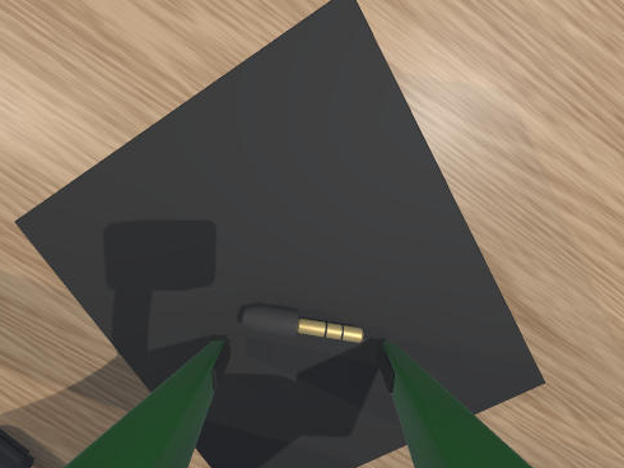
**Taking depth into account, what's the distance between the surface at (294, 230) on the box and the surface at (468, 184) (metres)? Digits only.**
0.132

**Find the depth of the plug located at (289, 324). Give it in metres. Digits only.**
0.116

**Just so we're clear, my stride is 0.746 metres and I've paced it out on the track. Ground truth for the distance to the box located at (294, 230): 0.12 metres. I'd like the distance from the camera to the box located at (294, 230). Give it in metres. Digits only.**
0.12

